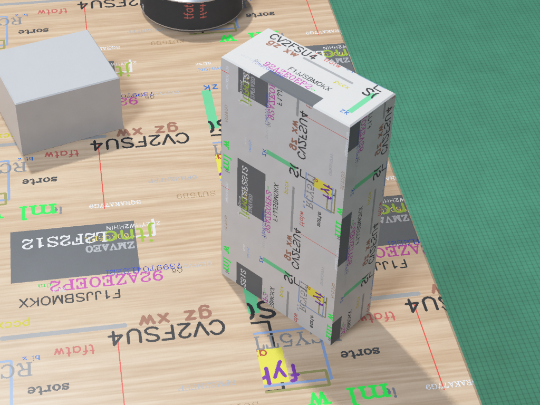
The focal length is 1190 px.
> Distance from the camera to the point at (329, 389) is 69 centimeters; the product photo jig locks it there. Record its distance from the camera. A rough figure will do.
The camera is 69 centimeters from the point at (329, 389).
